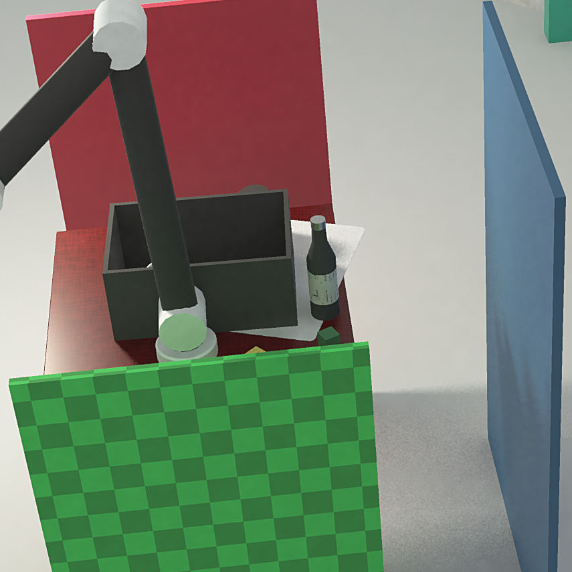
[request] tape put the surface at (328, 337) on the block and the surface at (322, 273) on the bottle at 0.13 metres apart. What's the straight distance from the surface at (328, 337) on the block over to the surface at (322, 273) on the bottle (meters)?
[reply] 0.13
